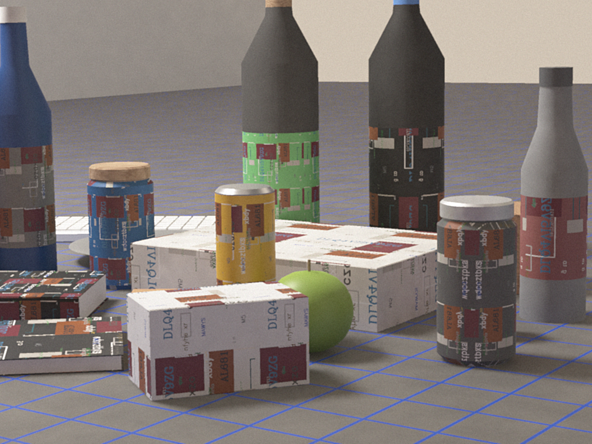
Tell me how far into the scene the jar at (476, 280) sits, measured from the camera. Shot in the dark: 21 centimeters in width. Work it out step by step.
Physical span ≈ 6.2 cm
Opposite edges: (437, 280), (516, 281)
Apparent span = √((516 - 437)² + (281 - 280)²) = 79 px
Focal length ≈ 1330 px
Distance = focal length · physical span / apparent span = 1330 · 6.2 / 79 = 104.4 cm
